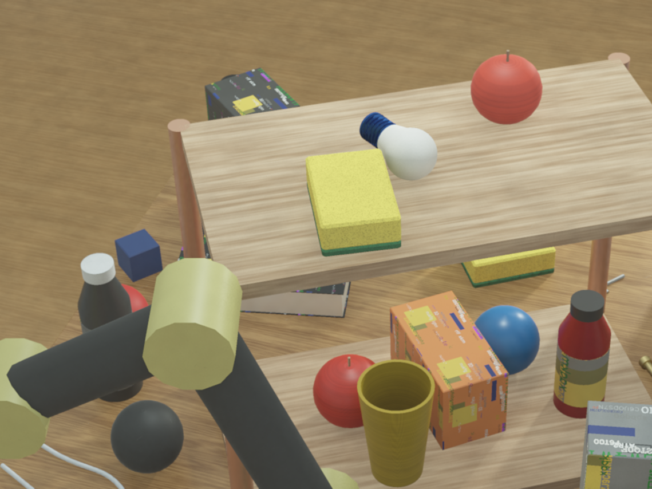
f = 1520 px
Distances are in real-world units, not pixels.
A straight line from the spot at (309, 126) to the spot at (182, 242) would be 0.17 m long.
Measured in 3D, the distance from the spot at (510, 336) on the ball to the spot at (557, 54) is 2.14 m.
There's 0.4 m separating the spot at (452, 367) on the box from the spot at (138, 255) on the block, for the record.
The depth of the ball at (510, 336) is 1.41 m.
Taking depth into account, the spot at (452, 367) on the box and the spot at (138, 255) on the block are 0.4 m apart.
